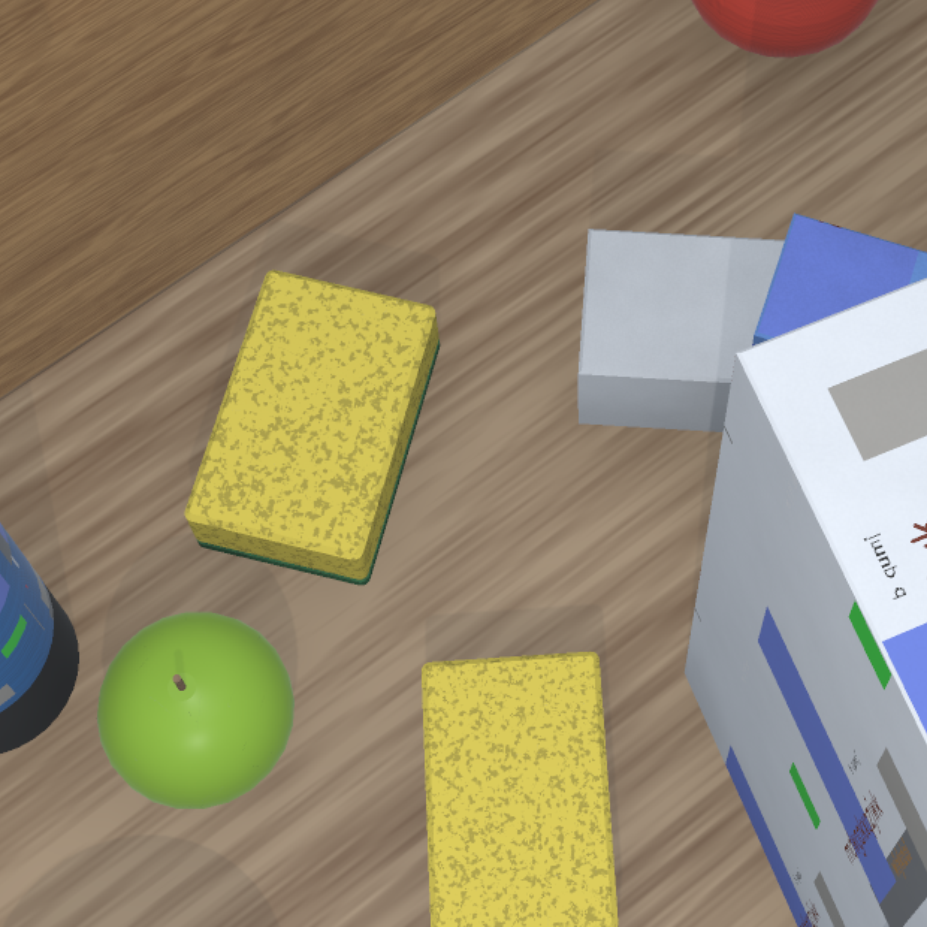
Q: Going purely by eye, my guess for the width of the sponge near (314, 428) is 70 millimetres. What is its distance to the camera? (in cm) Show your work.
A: Actual span: about 6.4 cm
Edge pixels: (223, 398), (406, 453)
Span in pixels = sqrt((406 - 223)^2 + (453 - 398)^2) = 191 px
Focal length: about 2230 px
Distance = focal length * actual span / span in pixels = 2230 * 6.4 / 191 = 74.7 cm
